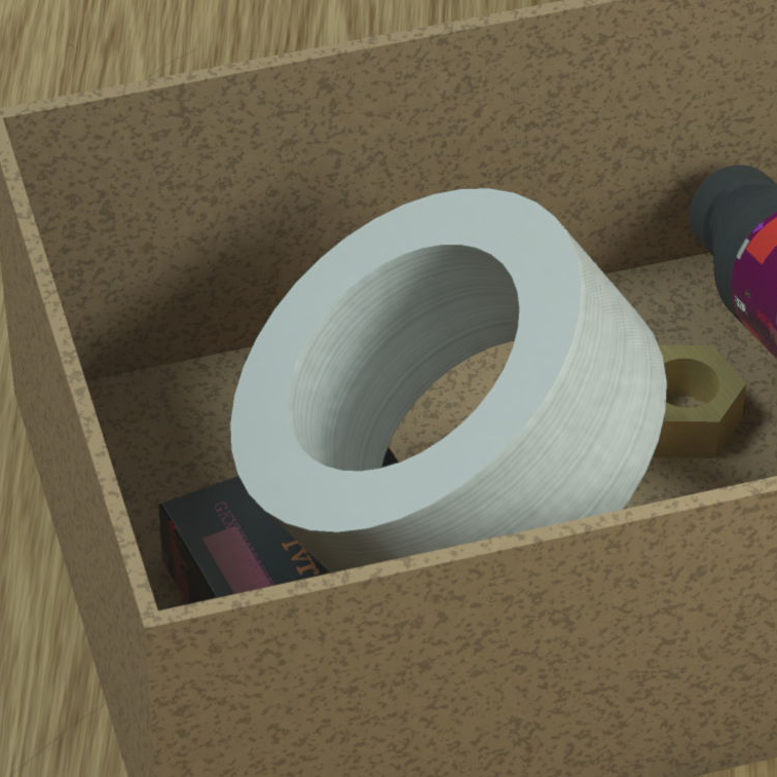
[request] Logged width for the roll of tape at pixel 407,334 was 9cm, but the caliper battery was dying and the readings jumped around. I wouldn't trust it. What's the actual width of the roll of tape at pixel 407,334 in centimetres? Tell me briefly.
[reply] Around 12.1 cm, I'd say.
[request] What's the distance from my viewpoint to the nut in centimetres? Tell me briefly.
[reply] Depth: 108 cm.
